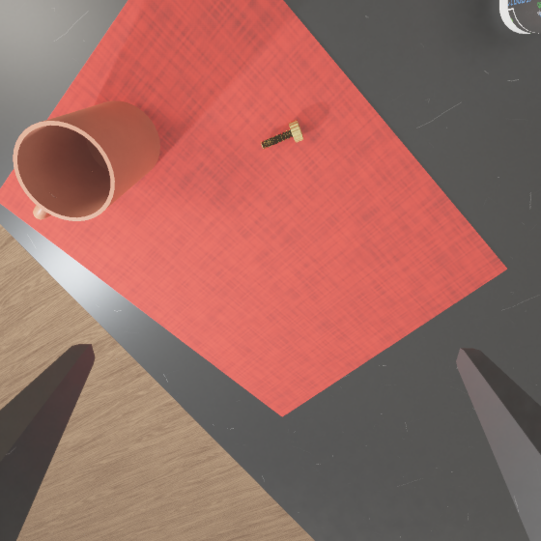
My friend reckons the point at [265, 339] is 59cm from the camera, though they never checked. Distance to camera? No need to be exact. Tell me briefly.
Roughly 51cm.
